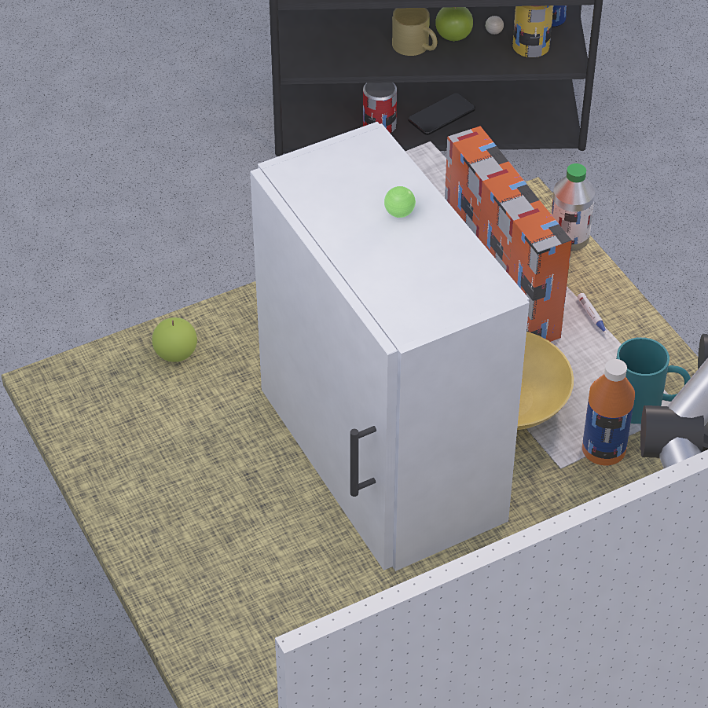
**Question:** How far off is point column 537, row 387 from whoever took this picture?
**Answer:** It's 286cm away.

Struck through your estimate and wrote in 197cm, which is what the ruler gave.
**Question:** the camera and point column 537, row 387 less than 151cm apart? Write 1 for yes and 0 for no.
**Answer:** 0

